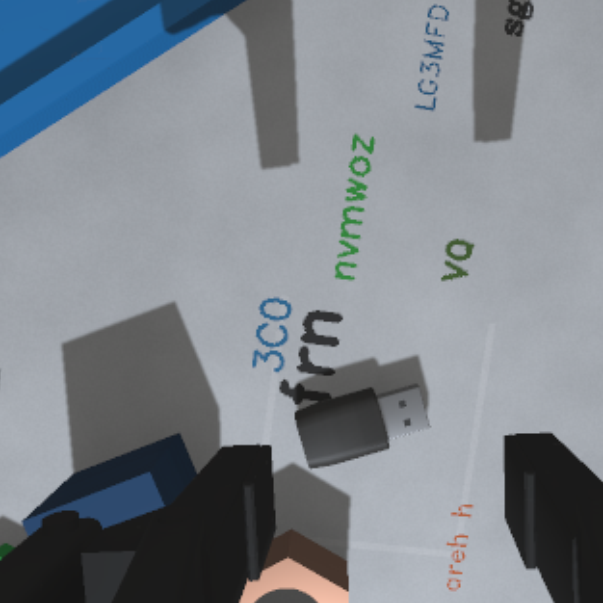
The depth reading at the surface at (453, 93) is 17.6 centimetres.
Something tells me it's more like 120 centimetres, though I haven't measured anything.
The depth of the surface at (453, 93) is 17.6 centimetres.
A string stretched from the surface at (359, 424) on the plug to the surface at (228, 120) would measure 8.8 centimetres.
